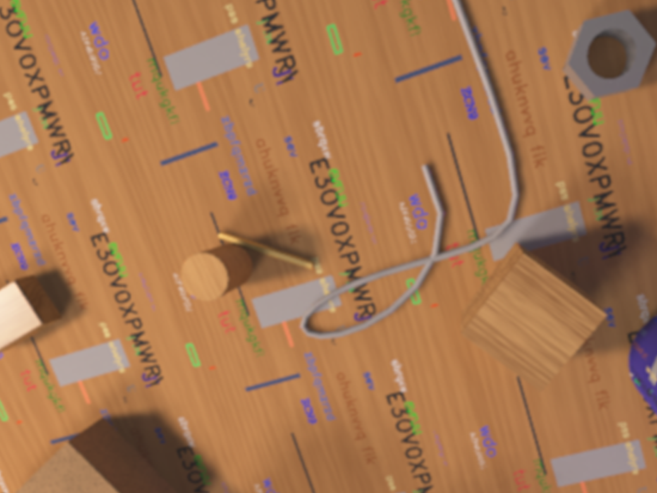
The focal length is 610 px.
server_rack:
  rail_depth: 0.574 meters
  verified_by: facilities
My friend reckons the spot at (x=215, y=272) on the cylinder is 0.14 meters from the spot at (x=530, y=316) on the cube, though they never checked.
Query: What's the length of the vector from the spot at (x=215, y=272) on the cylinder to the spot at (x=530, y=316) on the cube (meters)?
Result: Approximately 0.178 meters.
